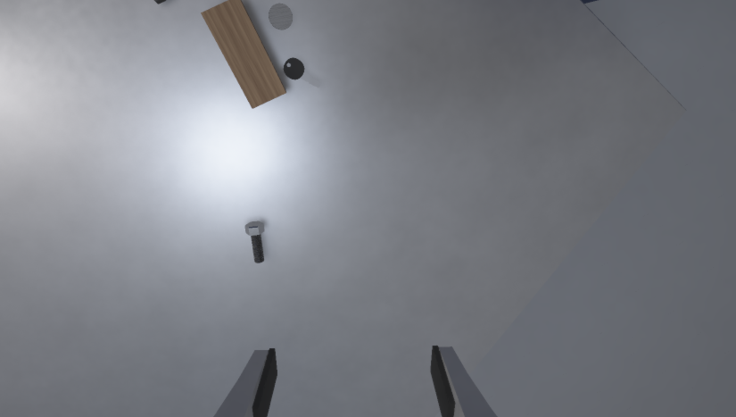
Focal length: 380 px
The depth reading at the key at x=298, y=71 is 402 millimeters.
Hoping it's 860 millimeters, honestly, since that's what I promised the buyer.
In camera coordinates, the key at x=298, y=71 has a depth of 402 millimeters.
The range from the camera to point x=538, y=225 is 523 millimeters.
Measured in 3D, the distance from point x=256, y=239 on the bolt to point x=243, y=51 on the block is 204 millimeters.
